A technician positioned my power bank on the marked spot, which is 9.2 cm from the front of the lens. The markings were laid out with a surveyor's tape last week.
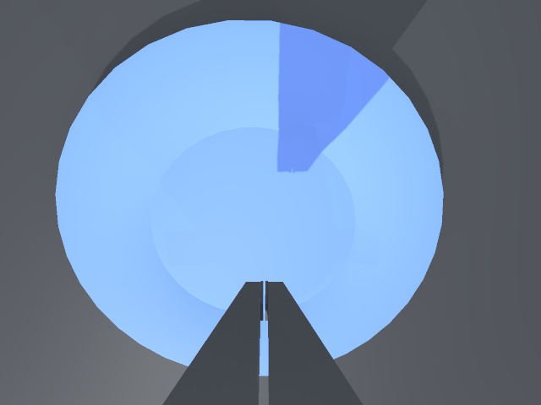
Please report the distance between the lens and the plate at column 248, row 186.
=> 16.1 cm
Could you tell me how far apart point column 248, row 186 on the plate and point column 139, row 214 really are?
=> 7 cm
